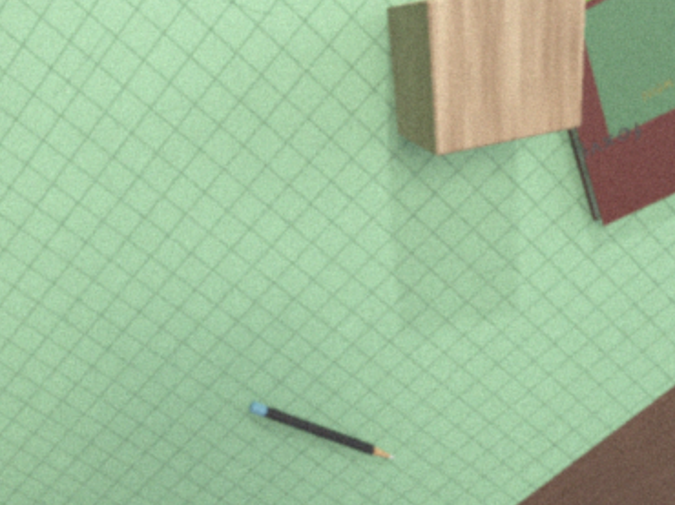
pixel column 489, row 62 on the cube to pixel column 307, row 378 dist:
20.1 cm
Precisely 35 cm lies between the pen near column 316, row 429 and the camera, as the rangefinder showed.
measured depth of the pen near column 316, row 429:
35 cm
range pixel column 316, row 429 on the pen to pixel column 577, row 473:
147.2 cm
